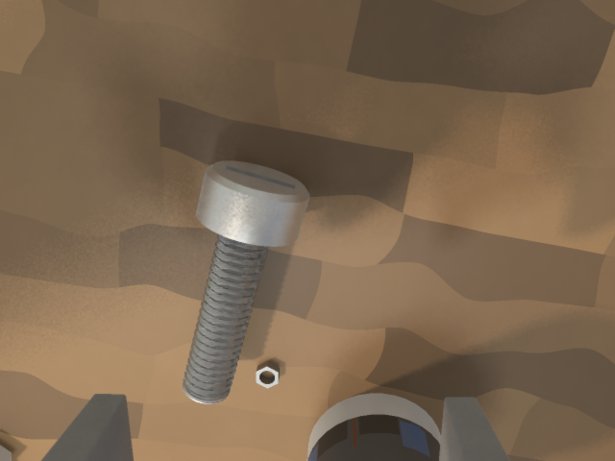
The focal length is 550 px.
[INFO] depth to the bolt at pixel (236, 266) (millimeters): 200
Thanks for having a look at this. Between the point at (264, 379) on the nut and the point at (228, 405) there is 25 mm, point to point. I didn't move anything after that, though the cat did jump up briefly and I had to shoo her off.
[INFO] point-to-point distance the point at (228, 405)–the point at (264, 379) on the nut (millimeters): 25
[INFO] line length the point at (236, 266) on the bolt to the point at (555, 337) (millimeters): 148
